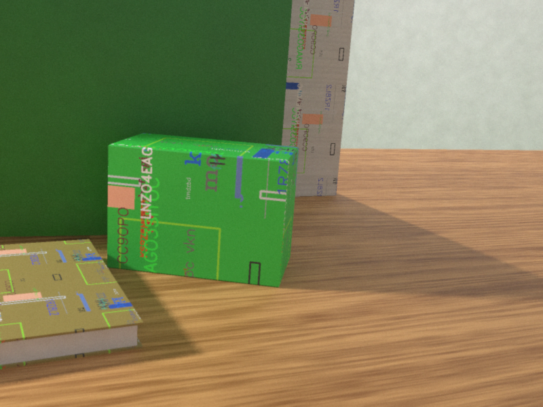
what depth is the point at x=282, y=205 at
Seen from the camera, the point at x=282, y=205 lies at a depth of 32.7 cm.
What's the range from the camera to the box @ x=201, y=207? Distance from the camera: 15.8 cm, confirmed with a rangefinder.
Measured from the camera, the box @ x=201, y=207 is 15.8 cm away.
